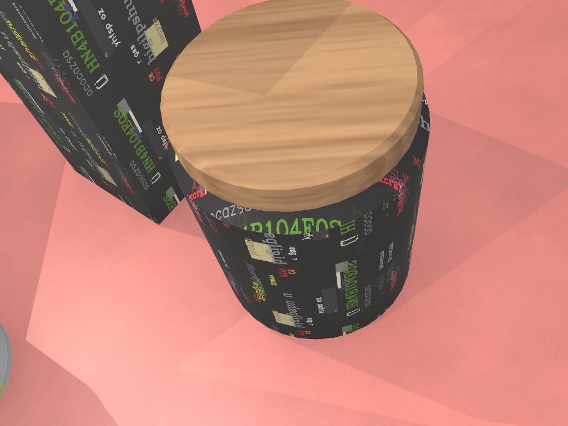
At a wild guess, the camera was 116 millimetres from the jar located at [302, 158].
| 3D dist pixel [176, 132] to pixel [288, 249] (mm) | 49 |
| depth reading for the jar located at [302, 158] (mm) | 148 |
